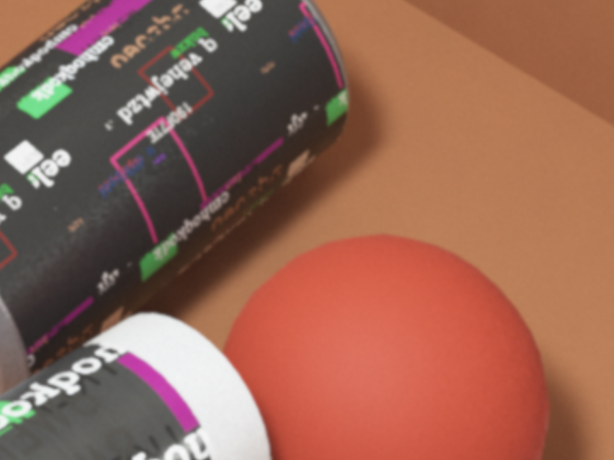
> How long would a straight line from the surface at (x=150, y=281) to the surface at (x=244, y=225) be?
~2.2 inches.
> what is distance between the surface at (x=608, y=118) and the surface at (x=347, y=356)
~6.6 inches.
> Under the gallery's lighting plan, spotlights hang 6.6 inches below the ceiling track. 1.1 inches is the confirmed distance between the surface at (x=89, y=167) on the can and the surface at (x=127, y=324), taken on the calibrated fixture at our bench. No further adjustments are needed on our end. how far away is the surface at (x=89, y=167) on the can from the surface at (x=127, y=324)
1.1 inches.
